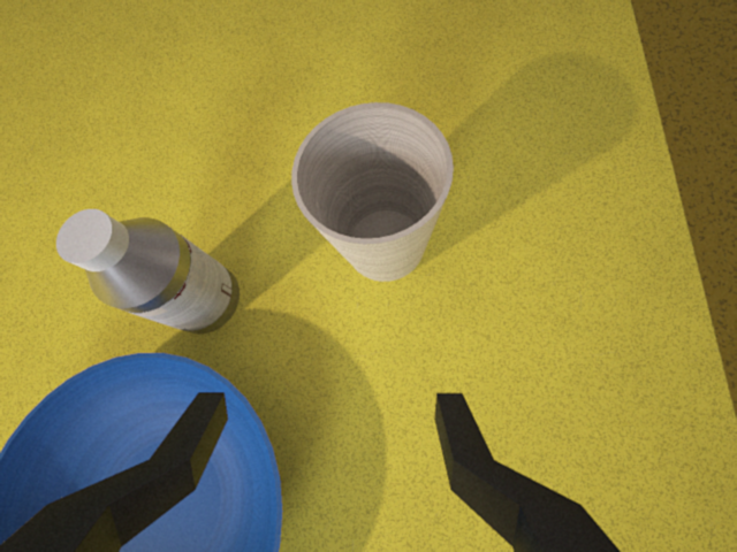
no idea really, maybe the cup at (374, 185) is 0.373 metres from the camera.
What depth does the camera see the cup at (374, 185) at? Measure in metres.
0.297 metres.

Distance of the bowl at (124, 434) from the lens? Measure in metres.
0.291 metres.

